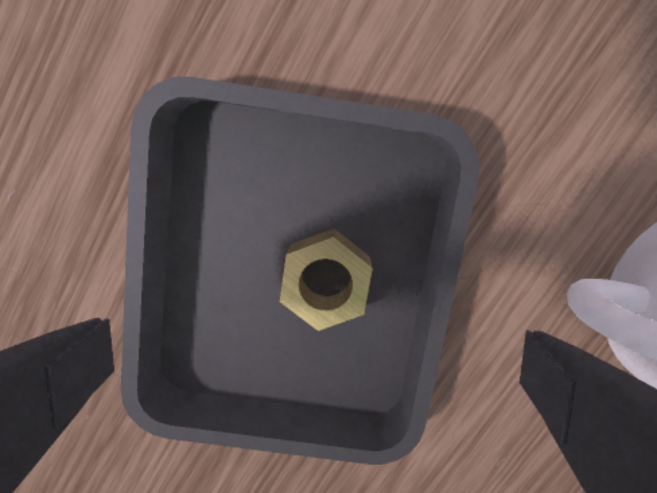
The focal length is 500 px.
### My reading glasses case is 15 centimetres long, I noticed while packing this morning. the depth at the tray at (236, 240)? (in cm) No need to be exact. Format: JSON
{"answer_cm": 20}

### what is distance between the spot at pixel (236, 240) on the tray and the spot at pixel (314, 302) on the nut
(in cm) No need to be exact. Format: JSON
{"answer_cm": 4}

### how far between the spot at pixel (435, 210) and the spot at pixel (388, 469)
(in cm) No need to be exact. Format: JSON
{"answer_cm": 12}

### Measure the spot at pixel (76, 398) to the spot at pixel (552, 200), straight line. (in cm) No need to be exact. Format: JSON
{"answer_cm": 18}

